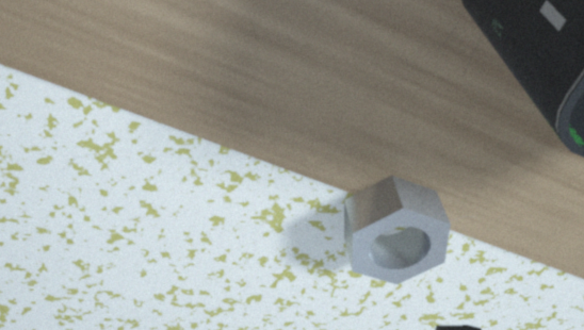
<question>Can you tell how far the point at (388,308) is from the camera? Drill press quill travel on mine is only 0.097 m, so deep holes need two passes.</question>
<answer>0.32 m.</answer>
